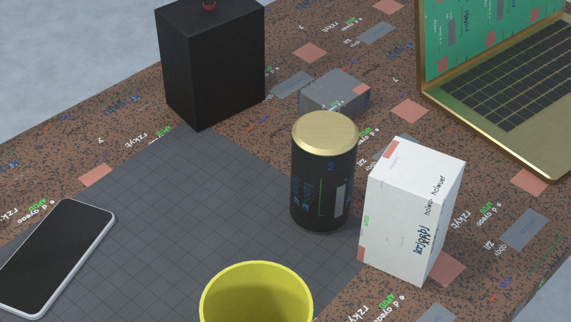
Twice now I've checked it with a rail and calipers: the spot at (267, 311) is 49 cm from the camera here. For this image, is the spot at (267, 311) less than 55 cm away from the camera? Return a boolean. True
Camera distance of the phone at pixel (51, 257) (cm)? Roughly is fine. 55
